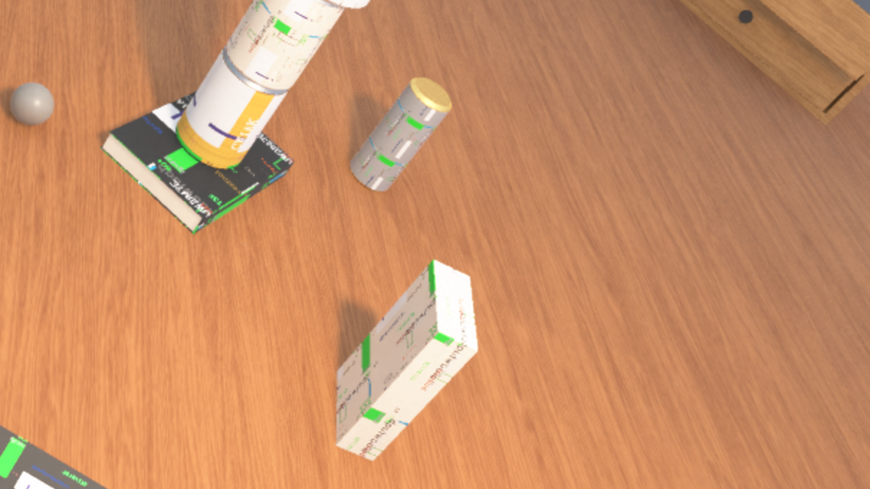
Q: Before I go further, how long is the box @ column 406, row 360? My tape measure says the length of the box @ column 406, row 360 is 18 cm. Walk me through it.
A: Real span = 18.0 cm (your figure)
There's nothing to calculate: the length is 18.0 cm.
